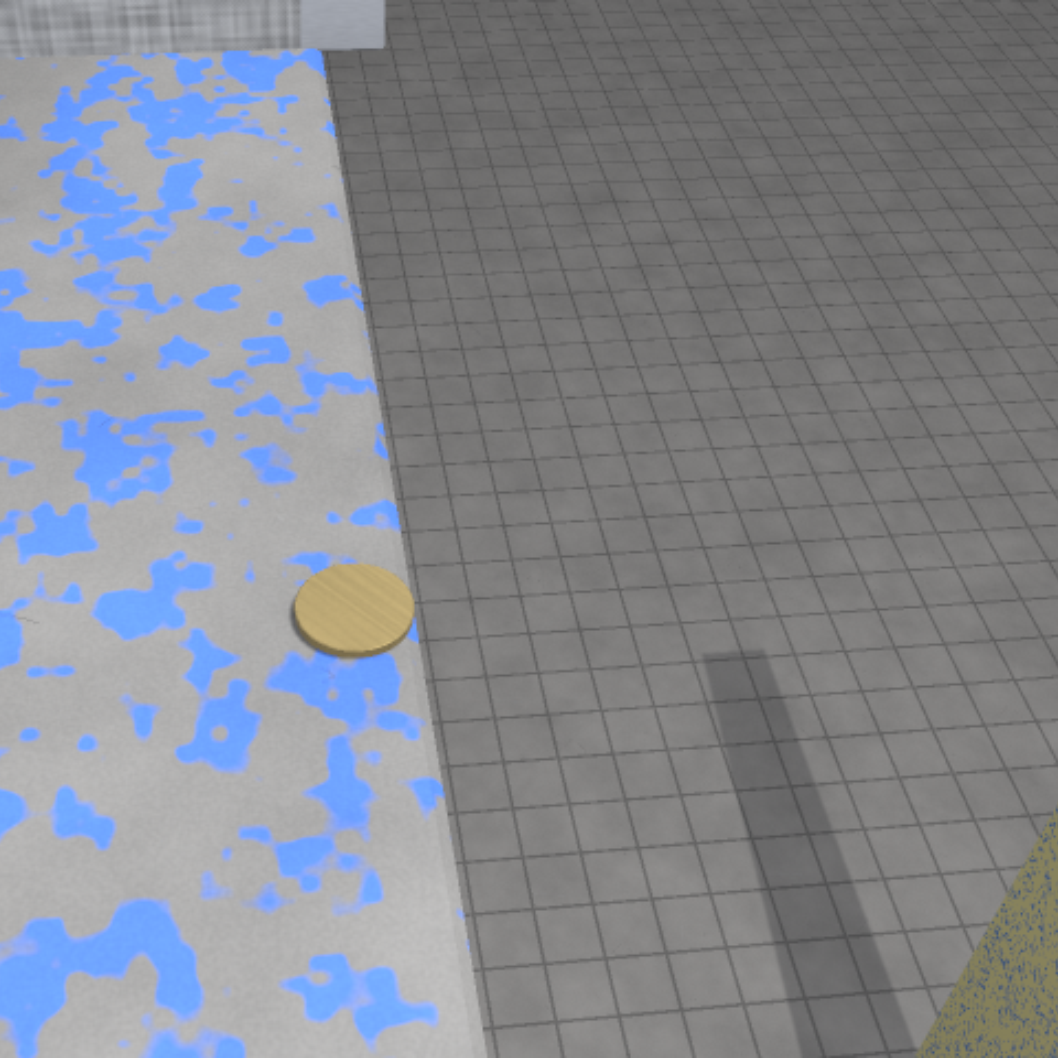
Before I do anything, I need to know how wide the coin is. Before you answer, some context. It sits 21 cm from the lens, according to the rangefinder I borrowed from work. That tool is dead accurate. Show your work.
Distance from the camera = 21.0 cm (from the question)
Opposite edges: (296, 610), (413, 610)
Size in the image = 413 - 296 = 117 px
Focal length: about 1510 px
Actual size = distance from the camera * size in the image / focal length = 21.0 * 117 / 1510 = 1.6 cm
